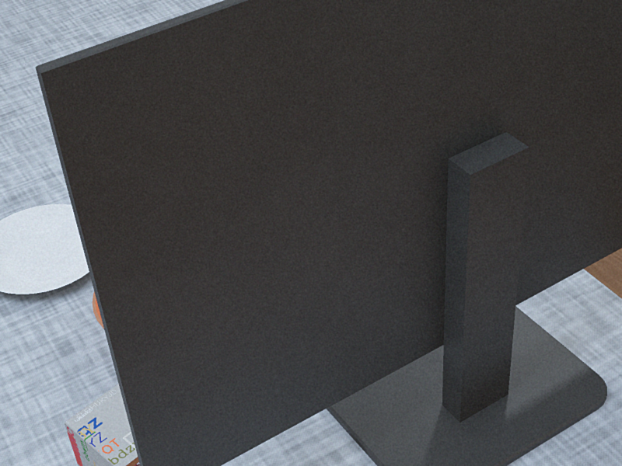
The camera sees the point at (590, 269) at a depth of 2209 mm.
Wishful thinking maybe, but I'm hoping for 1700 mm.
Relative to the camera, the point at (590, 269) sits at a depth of 2209 mm.
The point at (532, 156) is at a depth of 829 mm.
